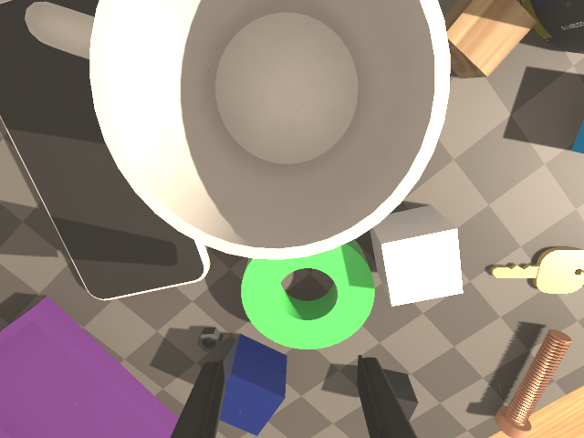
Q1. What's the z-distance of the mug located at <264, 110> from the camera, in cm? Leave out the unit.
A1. 17.3

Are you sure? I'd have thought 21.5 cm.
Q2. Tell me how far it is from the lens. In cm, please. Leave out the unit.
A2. 17.3

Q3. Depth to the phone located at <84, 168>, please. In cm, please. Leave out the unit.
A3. 18

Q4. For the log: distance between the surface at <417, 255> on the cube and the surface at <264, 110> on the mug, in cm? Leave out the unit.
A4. 10

